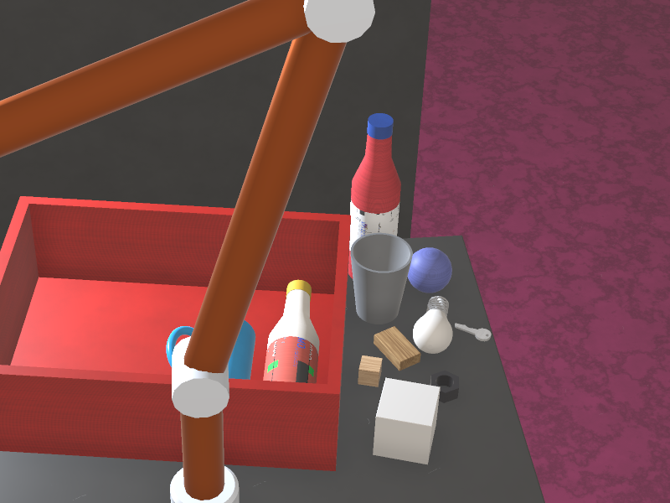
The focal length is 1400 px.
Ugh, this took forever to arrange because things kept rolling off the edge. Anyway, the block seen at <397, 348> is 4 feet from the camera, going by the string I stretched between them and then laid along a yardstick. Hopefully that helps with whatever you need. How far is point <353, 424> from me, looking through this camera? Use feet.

3.8 feet.

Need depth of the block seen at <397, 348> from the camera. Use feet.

I'll go with the given 4 feet.

